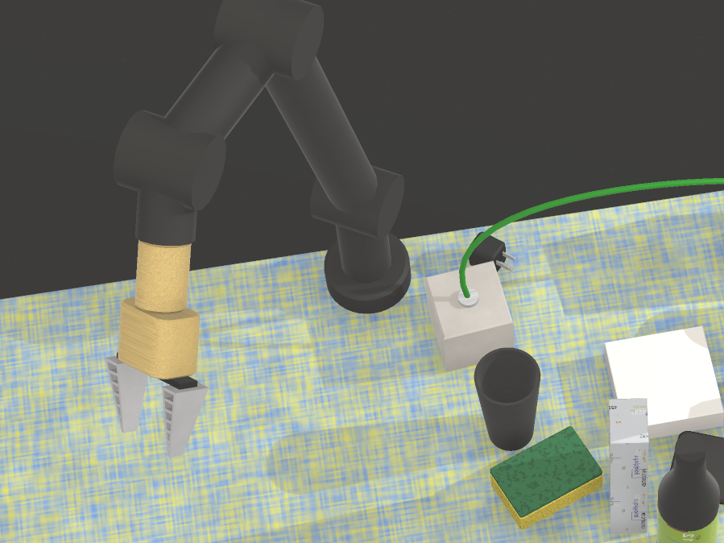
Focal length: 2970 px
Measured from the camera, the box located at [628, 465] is 2.9 m away.
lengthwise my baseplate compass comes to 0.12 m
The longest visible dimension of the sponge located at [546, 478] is 0.1 m.
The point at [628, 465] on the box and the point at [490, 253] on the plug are 0.4 m apart.
